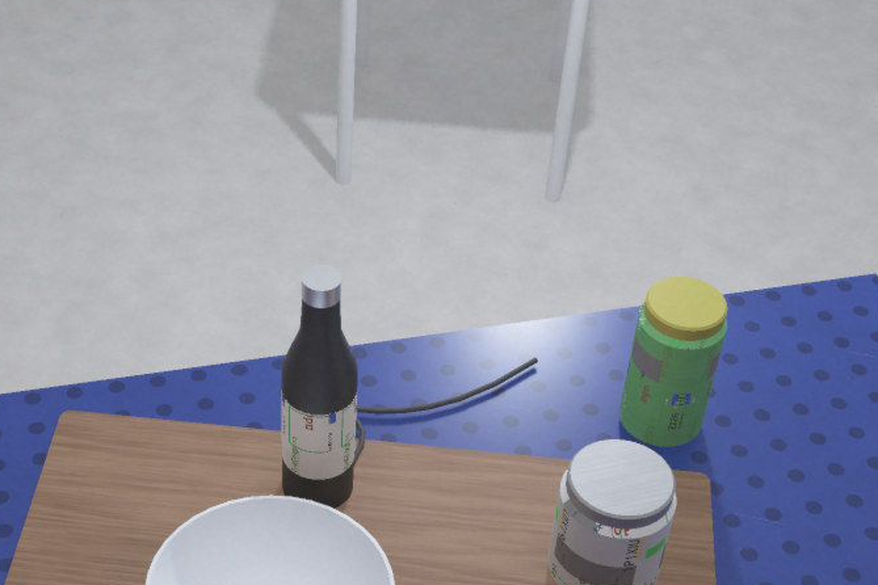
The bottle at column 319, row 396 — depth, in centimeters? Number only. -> 128
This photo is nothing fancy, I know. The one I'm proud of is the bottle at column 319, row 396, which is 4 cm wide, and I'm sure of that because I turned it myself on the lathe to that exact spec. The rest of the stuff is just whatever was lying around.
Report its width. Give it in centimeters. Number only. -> 4
